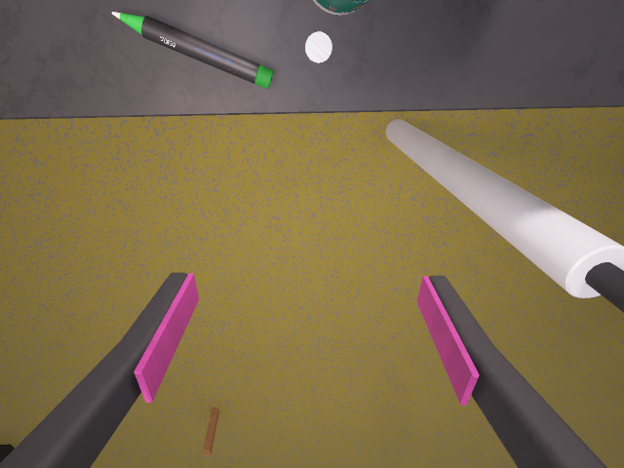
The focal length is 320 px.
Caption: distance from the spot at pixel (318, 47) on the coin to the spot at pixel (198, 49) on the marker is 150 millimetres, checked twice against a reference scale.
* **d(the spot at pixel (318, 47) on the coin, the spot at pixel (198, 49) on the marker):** 150 millimetres
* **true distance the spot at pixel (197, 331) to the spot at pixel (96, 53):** 2262 millimetres
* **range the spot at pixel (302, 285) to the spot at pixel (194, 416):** 1754 millimetres
